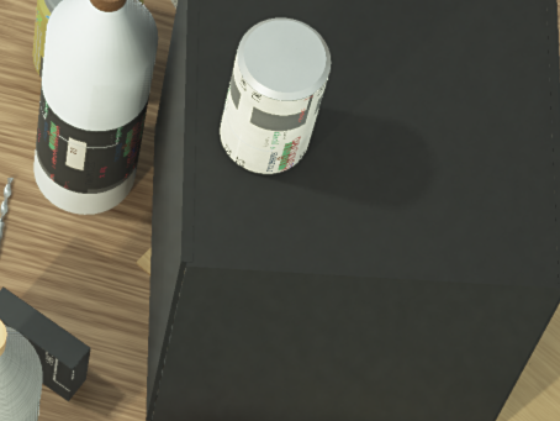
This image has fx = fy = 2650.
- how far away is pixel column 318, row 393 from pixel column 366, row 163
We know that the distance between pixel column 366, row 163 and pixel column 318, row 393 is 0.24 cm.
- 0.24 cm can't be right. It looks like about 0.24 meters.
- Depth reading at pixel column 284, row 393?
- 2.12 meters
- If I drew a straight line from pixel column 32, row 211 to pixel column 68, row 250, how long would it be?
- 0.05 meters
